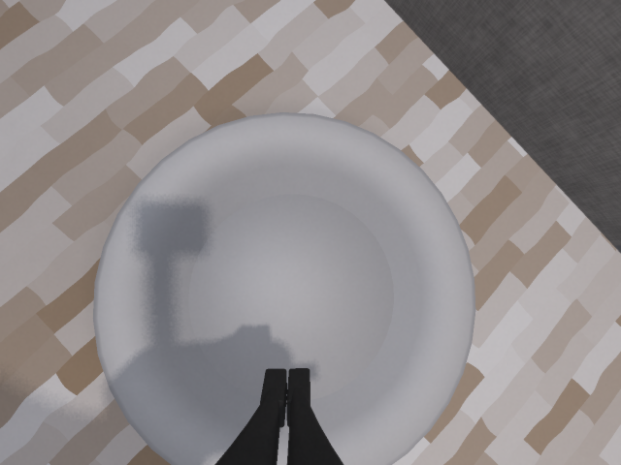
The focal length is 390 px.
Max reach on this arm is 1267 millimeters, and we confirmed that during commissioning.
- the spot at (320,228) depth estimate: 290 millimeters
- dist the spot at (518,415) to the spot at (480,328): 73 millimeters
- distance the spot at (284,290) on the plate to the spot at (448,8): 590 millimeters
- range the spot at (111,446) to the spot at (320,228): 203 millimeters
